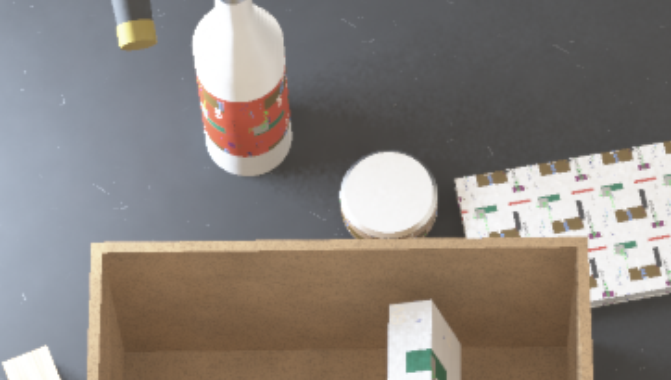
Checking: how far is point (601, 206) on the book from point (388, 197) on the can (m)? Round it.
0.2 meters
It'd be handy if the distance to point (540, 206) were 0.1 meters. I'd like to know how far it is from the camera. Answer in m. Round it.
3 meters
